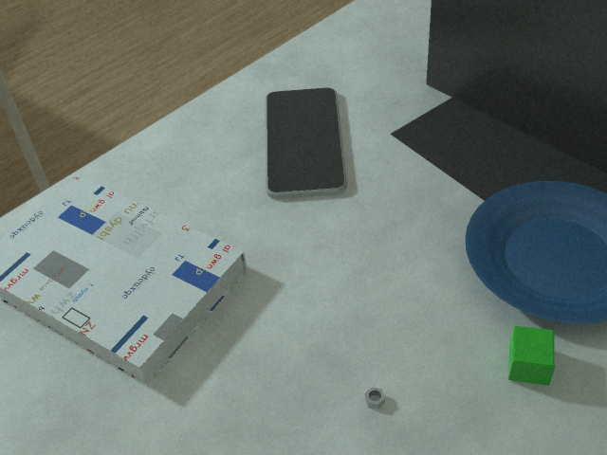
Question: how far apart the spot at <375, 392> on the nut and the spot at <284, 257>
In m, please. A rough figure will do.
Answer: Approximately 0.15 meters

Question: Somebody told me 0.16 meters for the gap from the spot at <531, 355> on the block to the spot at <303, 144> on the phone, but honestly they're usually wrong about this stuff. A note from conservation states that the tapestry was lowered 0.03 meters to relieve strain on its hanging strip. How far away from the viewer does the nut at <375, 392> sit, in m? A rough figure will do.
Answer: Approximately 0.56 meters

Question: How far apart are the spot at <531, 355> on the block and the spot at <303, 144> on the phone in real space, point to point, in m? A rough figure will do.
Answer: Approximately 0.3 meters

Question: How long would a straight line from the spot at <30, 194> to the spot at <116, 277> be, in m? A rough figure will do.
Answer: Approximately 1.53 meters

